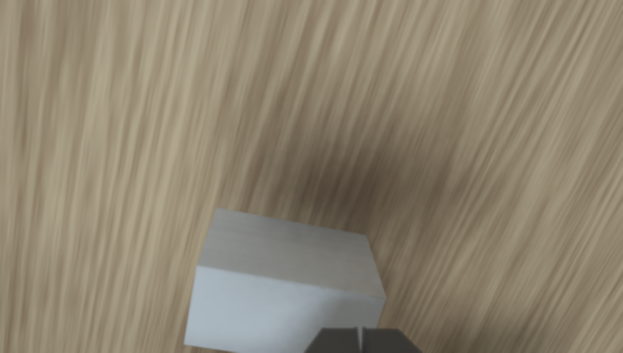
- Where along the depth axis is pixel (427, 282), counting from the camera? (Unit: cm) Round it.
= 20
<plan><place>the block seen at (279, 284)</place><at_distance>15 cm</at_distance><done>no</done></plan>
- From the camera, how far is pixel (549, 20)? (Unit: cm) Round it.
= 16
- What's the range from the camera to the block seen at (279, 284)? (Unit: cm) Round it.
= 14
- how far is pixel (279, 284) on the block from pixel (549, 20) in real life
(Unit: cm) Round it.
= 13
